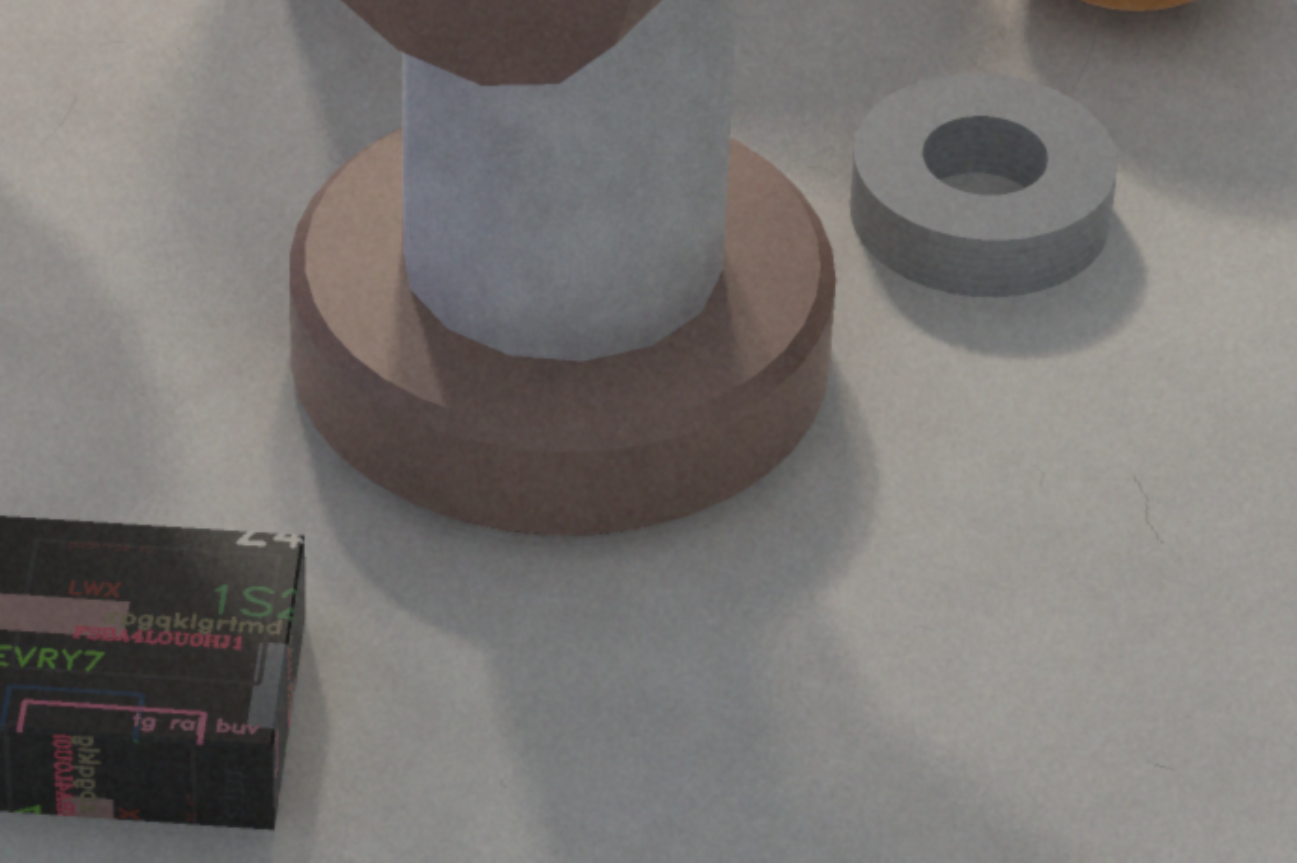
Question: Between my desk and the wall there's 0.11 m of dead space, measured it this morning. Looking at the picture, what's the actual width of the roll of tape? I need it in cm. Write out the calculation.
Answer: Depth ≈ 142.0 cm
Opposite edges: (853, 175), (1112, 195)
Span in the image = √((1112 - 853)² + (195 - 175)²) = 260 px
Focal length ≈ 5600 px
Real span = depth · span in the image / focal length = 142.0 · 260 / 5600 = 6.6 cm
